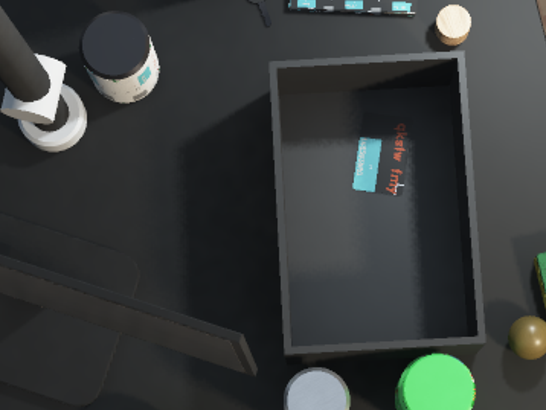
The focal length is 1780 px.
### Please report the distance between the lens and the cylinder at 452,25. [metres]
~1.91 meters

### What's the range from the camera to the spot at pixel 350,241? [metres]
~1.9 meters

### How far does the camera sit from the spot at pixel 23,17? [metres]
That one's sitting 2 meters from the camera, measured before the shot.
2 meters

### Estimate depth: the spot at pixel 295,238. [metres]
~1.94 meters

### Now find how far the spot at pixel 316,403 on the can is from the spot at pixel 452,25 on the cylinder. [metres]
~0.46 meters

